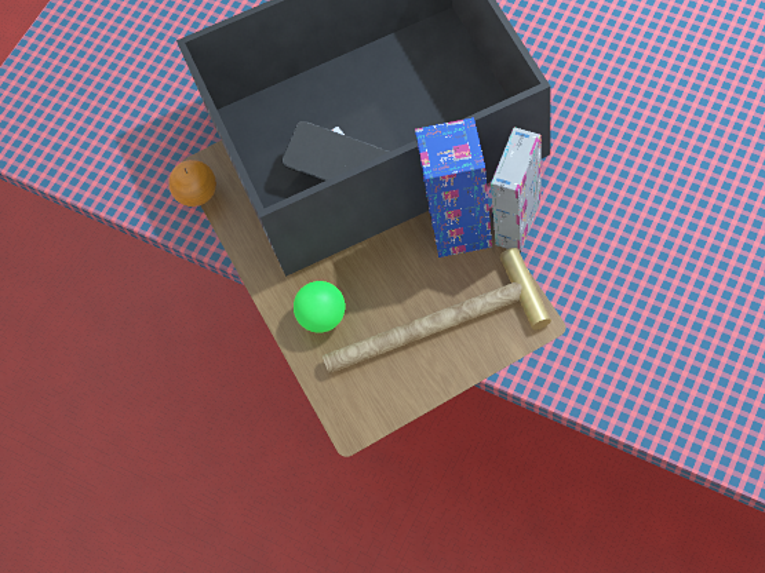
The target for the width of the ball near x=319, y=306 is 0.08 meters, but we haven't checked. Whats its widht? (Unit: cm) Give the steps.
Depth ≈ 160.4 cm
Endpoints: (294, 307), (343, 307)
Size in the image = 343 - 294 = 49 px
Focal length ≈ 1260 px
Actual size = depth · size in the image / focal length = 160.4 · 49 / 1260 = 6.2 cm
